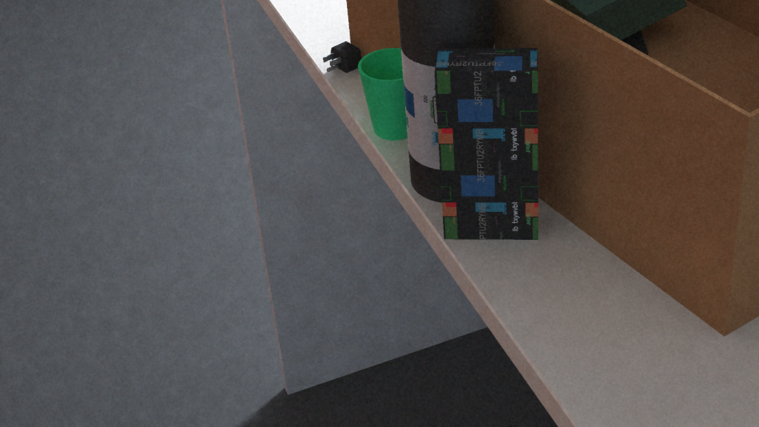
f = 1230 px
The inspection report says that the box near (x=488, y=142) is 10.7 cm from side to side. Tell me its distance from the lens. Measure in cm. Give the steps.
Real span ≈ 10.7 cm (given)
Edge pixels: (439, 143), (537, 143)
Apparent span = 537 − 439 = 98 px
Depth = focal length × real span ÷ apparent span = 1230 × 10.7 ÷ 98 = 134.3 cm
